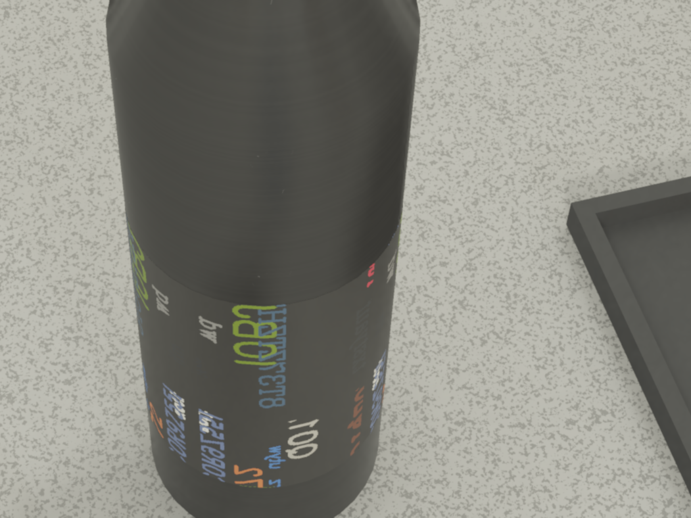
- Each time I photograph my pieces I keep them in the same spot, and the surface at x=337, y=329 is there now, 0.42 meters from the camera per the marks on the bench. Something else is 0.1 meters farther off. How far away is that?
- 0.52 meters
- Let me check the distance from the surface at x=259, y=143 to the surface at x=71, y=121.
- ~0.242 meters
